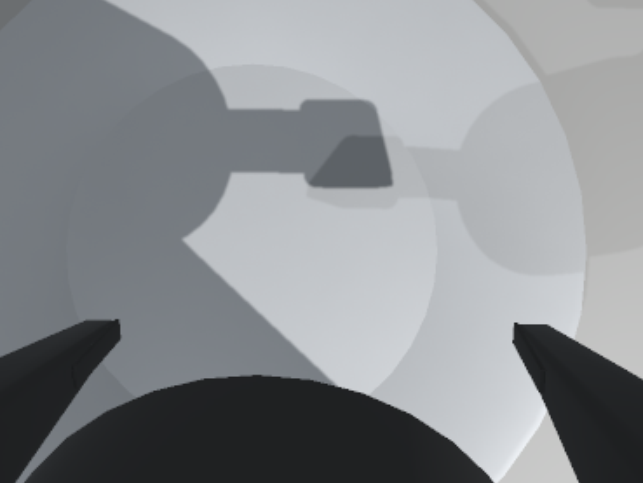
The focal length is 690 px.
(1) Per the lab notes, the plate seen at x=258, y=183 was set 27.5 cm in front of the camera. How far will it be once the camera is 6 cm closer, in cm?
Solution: 21.5 cm
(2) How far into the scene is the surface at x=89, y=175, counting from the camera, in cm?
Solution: approximately 28.1 cm
